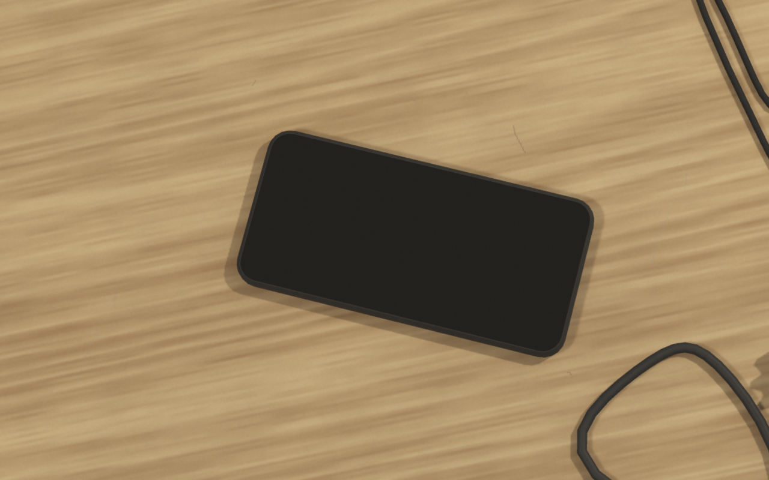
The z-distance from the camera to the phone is 41.7in.
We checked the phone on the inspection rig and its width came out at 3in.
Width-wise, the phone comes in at 3in.
